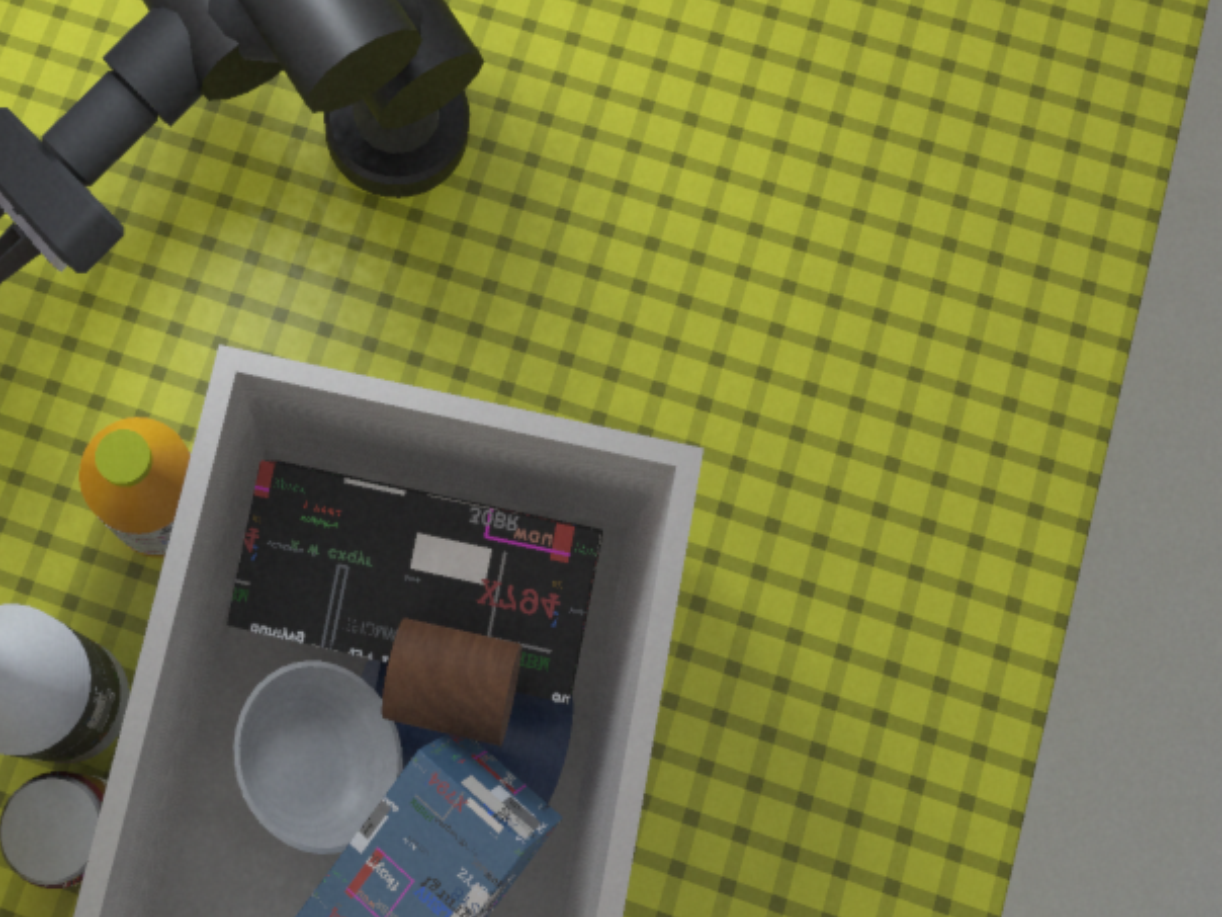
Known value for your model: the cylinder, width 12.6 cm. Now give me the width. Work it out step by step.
Actual size = 12.6 cm, as given
There's nothing to calculate: the width is 12.6 cm.
